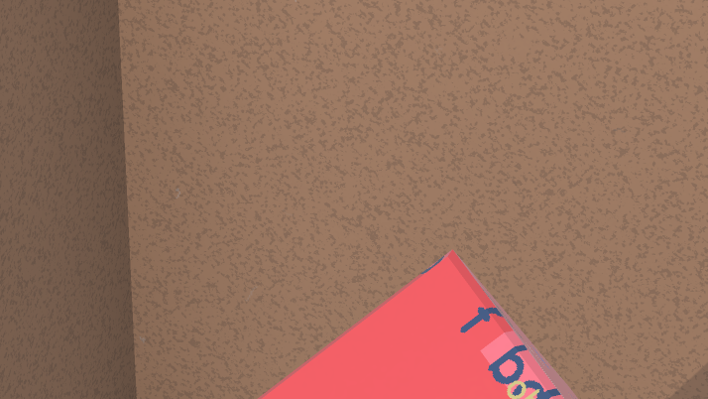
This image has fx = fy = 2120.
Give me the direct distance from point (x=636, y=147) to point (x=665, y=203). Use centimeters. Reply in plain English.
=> Roughly 1.2 cm.
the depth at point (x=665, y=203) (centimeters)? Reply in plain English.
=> Around 36.6 cm.
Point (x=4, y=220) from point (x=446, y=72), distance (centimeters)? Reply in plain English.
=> They're about 8 cm apart.
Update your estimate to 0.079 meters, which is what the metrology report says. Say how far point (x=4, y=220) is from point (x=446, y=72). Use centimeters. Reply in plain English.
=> From what you told me, 7.9 cm.
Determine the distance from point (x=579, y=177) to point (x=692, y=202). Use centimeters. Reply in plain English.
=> It comes to 1.9 cm.
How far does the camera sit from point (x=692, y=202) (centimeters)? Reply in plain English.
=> 35.9 cm from the camera.
